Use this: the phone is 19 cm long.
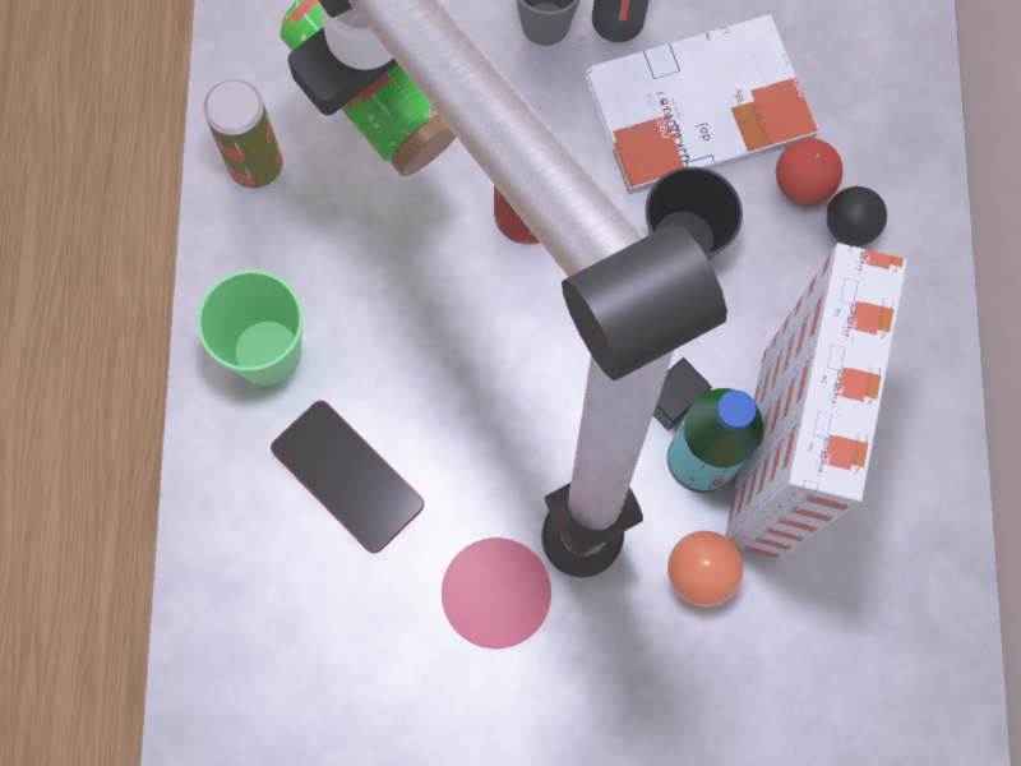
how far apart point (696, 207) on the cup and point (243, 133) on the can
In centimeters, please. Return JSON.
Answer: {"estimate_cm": 58}
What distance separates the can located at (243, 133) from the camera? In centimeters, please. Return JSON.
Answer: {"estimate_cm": 174}
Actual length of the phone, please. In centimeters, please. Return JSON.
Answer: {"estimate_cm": 19}
